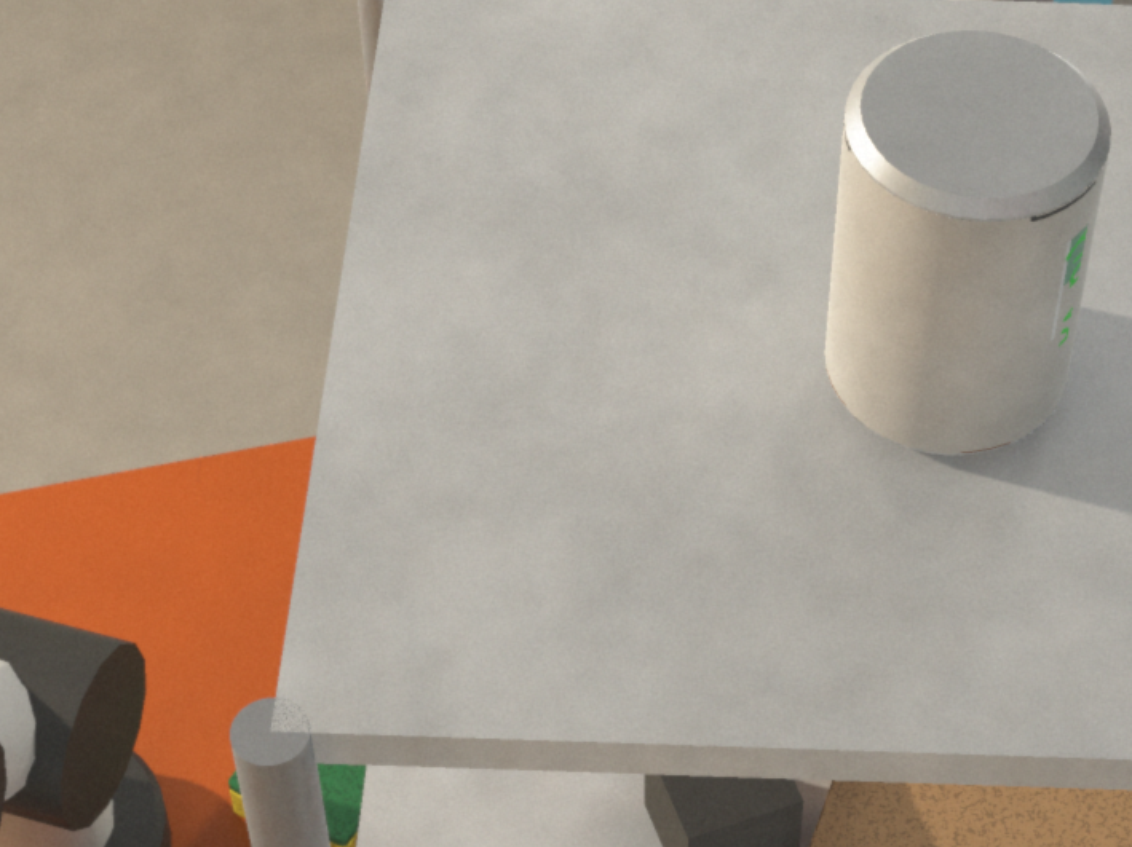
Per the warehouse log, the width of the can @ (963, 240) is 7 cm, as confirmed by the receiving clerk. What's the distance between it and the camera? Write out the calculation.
True span = 7.0 cm (as stated)
Edges: (836, 232), (1089, 253)
Apparent span = √((1089 − 836)² + (253 − 232)²) = 254 px
Focal length ≈ 2760 px
Distance from the camera = focal length × true span ÷ apparent span = 2760 × 7.0 ÷ 254 = 76.1 cm
